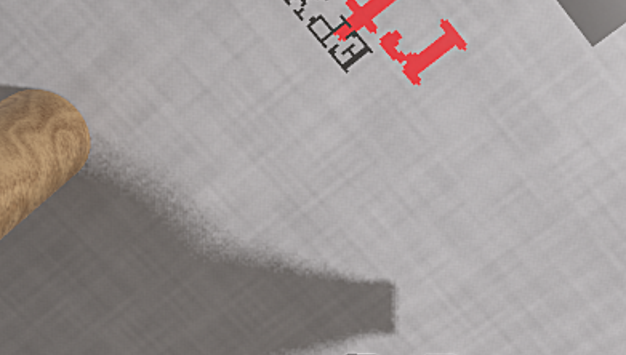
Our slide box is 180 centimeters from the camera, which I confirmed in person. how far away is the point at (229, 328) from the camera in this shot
~21.7 centimeters

